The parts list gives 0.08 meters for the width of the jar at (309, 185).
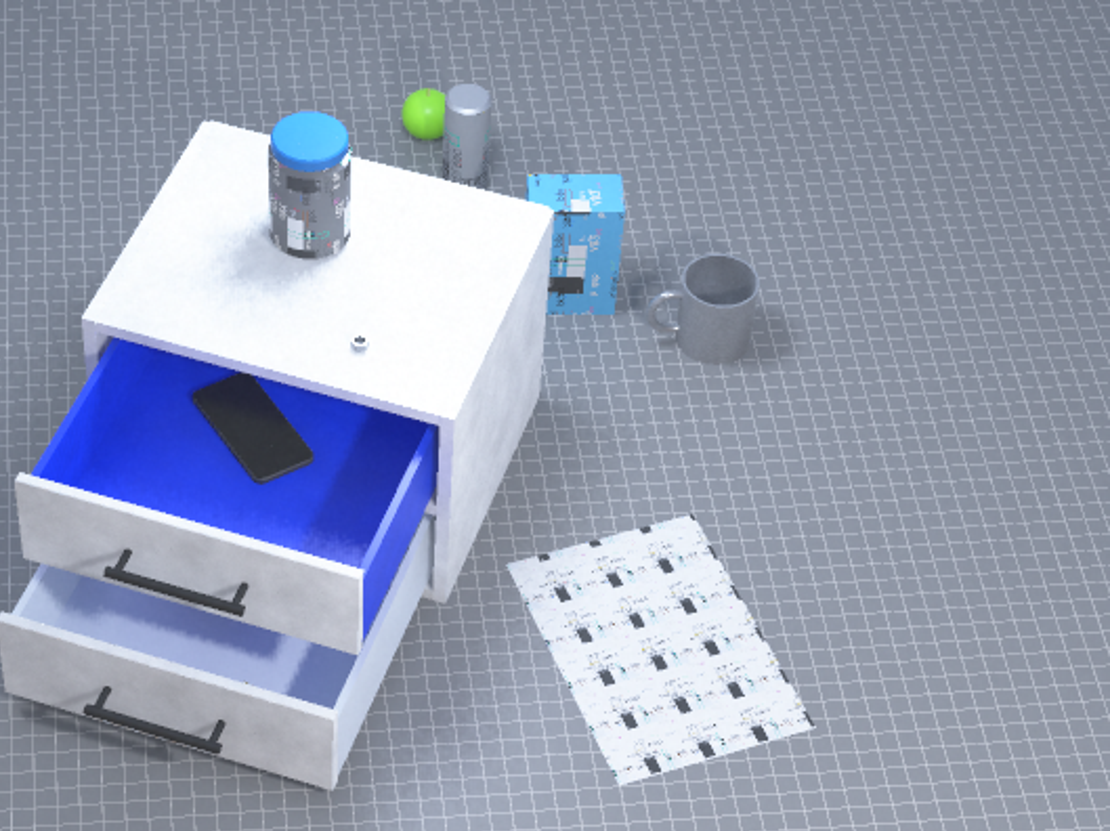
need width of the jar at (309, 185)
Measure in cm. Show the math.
Actual span ~ 8.0 cm (given)
Answer: 8.0 cm
